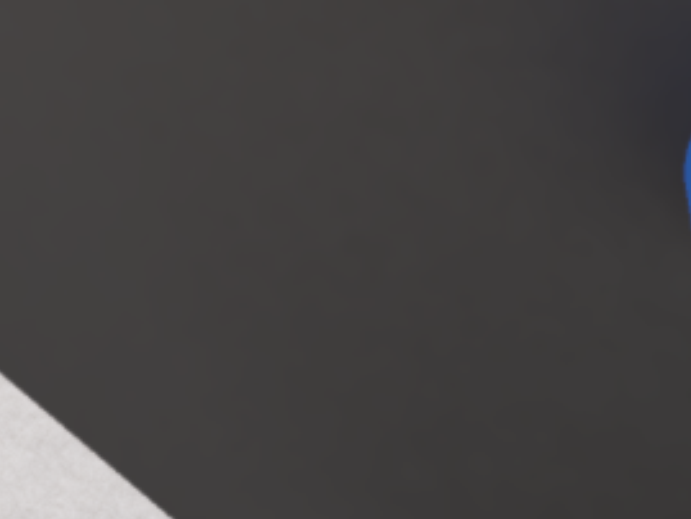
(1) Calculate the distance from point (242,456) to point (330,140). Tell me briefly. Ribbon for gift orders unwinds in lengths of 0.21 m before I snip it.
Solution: ~0.096 m
